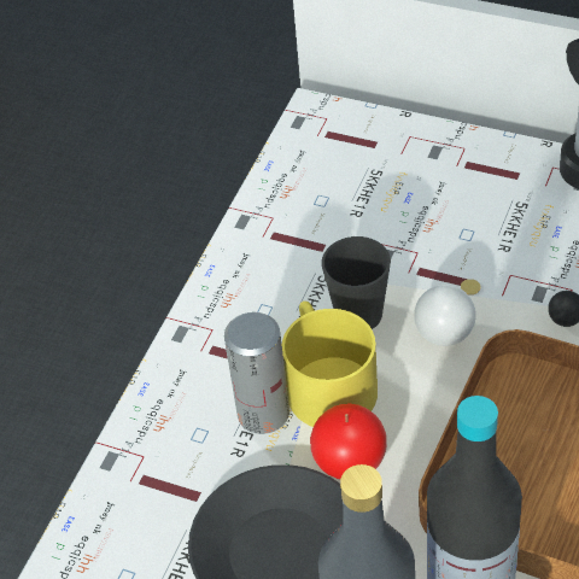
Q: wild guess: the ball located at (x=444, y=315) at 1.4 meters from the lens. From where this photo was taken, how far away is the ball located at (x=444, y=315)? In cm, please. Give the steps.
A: Real size: about 6.1 cm
Edges: (423, 294), (466, 336)
Size in the image = sqrt((466 - 423)^2 + (336 - 294)^2) = 60 px
Focal length: about 1480 px
Distance = focal length * real size / size in the image = 1480 * 6.1 / 60 = 150.5 cm
